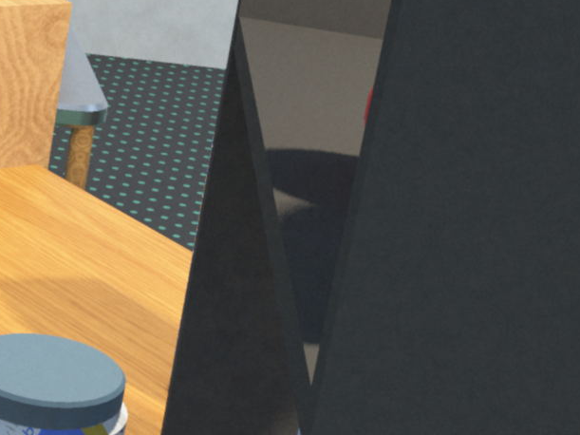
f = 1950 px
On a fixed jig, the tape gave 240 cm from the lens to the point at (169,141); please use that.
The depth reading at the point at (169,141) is 240 cm.
